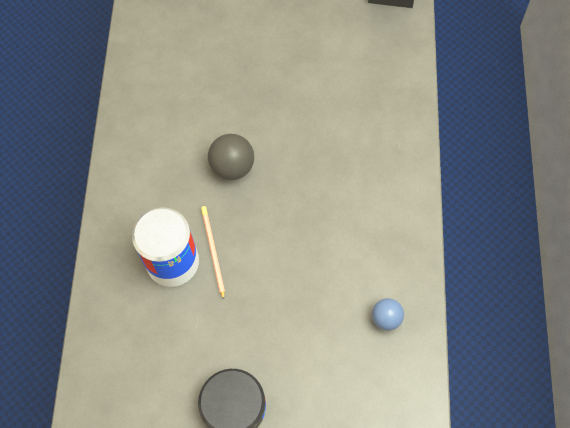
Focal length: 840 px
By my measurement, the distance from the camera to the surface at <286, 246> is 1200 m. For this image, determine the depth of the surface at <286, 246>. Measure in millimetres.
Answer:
It looks closer to 1183 millimetres, so I'd double-check that 1200 m.
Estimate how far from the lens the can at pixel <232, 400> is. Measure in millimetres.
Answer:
1064 millimetres
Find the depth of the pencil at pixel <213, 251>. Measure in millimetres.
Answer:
1176 millimetres
